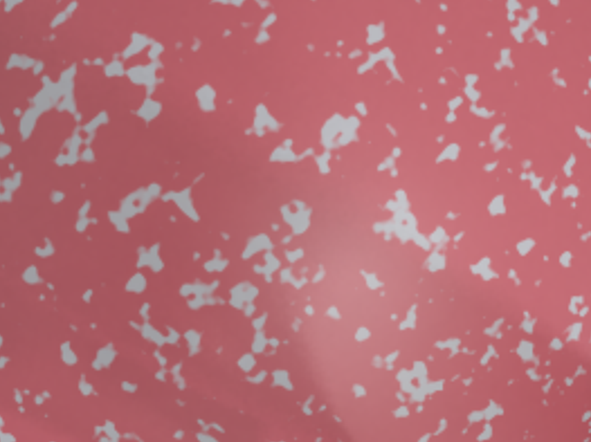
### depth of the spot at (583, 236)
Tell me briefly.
Estimated at 137 mm.

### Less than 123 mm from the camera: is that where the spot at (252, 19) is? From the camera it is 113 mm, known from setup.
yes

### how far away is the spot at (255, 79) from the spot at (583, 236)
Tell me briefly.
Straight line: 91 mm.

